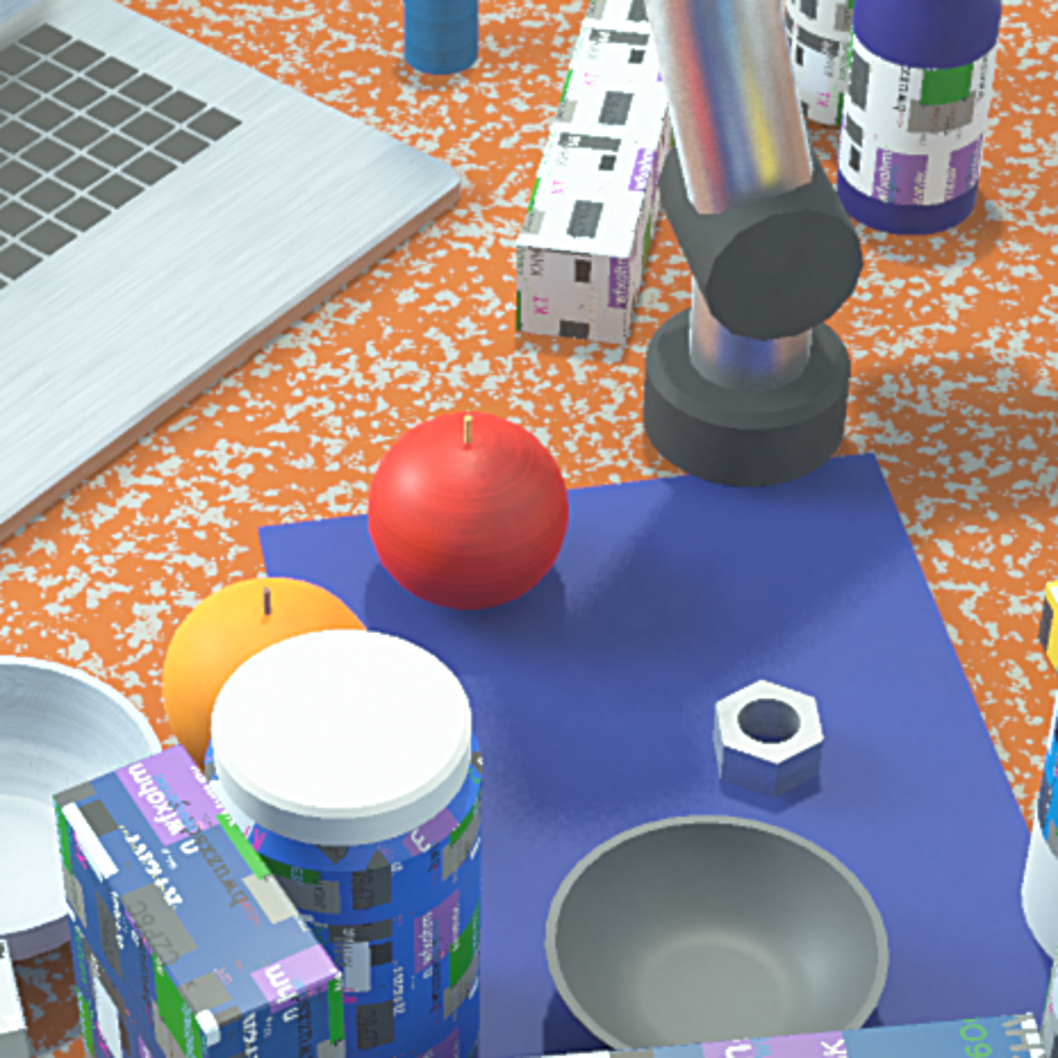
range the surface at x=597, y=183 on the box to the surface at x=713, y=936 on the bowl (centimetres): 33.9
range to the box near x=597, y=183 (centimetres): 123
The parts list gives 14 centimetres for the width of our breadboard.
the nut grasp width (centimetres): 3.4
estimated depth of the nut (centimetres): 107.1
